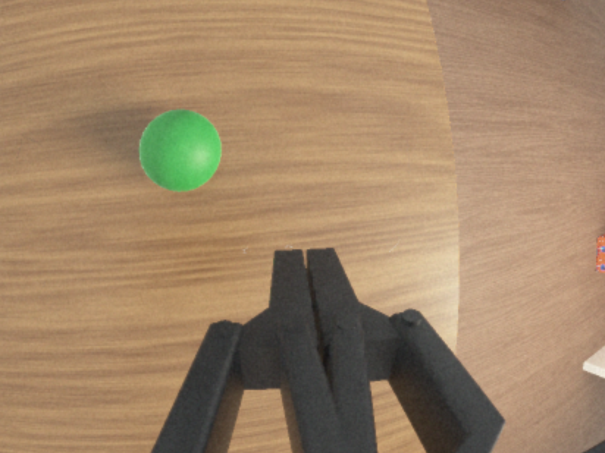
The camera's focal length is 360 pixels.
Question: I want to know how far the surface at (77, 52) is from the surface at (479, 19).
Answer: 65.6 inches

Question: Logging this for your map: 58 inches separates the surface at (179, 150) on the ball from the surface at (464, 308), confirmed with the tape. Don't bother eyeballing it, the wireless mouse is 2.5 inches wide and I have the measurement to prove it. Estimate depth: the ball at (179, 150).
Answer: 6.3 inches

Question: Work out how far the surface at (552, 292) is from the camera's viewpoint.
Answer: 62.2 inches

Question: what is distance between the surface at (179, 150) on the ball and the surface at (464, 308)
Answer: 58 inches

